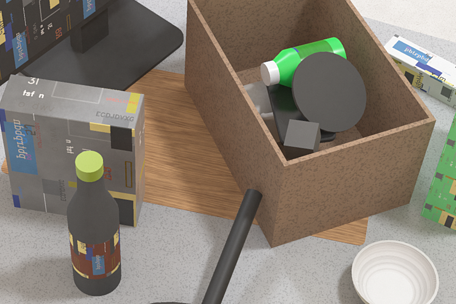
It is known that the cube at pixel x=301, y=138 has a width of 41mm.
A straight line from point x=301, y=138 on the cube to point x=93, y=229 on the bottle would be 276mm long.
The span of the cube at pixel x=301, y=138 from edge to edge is 41mm.
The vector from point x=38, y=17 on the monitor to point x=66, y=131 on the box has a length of 223mm.
